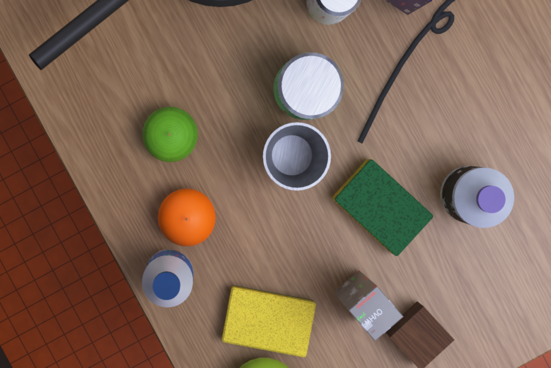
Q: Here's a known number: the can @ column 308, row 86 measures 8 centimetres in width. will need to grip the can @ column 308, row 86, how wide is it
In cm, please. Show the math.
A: Physical size ≈ 8.0 cm (as stated)
So the width is 8.0 cm.
